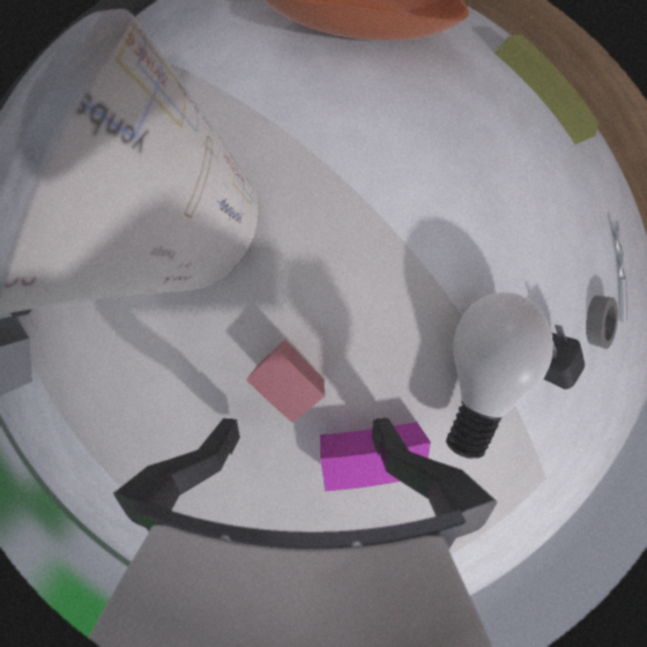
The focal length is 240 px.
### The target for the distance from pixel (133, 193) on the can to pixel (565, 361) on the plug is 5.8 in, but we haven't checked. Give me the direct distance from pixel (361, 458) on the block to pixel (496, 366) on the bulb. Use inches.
3 in

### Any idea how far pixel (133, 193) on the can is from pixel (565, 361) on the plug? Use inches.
7.7 in

